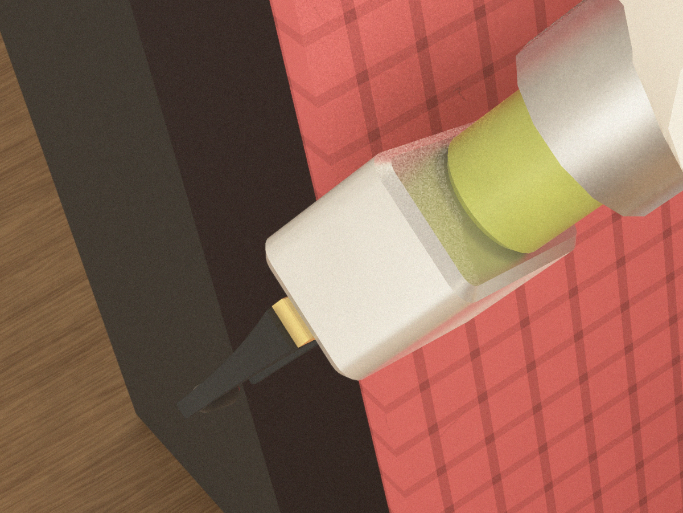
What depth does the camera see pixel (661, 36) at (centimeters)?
roughly 52.7 centimetres
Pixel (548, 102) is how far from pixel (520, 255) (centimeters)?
roughly 6.6 centimetres
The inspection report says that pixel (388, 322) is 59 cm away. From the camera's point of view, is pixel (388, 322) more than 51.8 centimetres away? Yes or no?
yes
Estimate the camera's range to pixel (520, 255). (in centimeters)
roughly 61.4 centimetres
